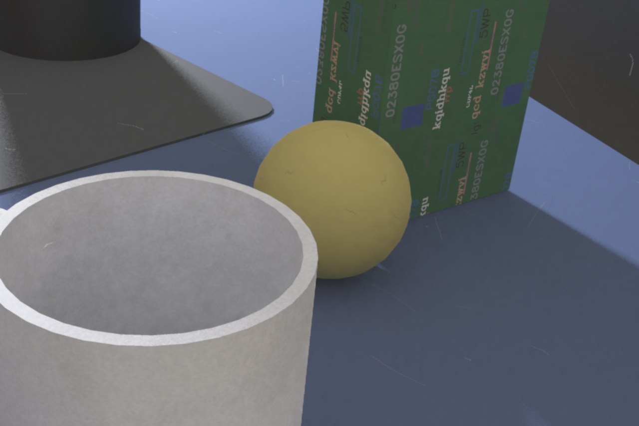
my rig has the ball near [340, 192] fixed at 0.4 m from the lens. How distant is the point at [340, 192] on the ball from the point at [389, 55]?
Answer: 0.084 m.
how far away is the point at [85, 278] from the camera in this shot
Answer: 0.292 m.
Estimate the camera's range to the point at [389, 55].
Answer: 0.441 m.
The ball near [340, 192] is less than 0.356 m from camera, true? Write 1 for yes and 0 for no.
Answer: 0
